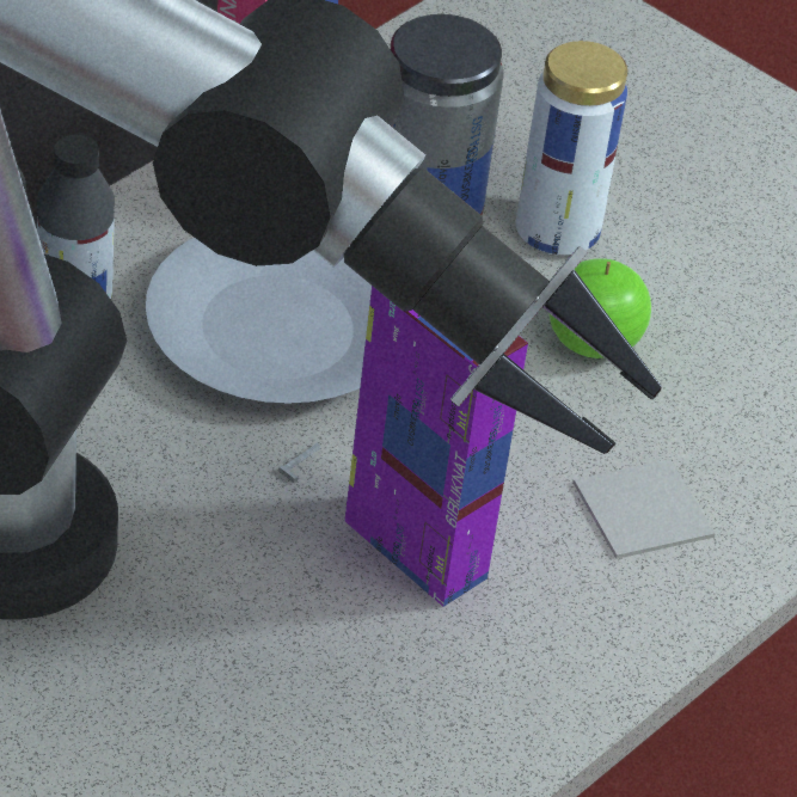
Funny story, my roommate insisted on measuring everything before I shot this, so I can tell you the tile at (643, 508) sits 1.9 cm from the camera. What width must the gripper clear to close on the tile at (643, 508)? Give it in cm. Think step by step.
1.9 cm can't be right, so I'll go by the picture.
Distance from the camera ≈ 185.4 cm
Edge pixels: (594, 519), (693, 497)
Span in the image = √((693 - 594)² + (519 - 497)²) = 101 px
Focal length ≈ 2820 px
True span = distance from the camera · span in the image / focal length = 185.4 · 101 / 2820 = 6.6 cm
